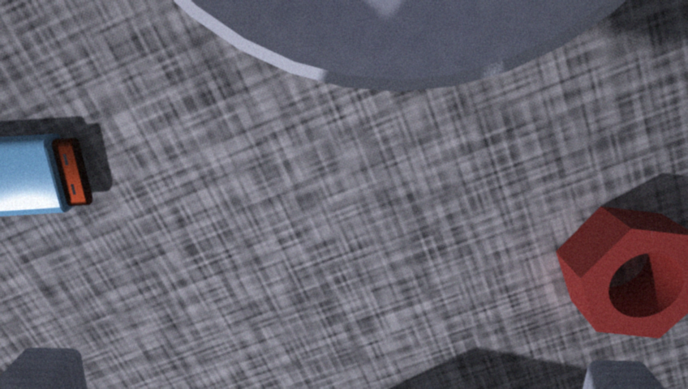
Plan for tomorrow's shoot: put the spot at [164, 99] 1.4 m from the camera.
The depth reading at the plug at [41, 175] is 0.162 m.
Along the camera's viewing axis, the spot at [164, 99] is 0.164 m out.
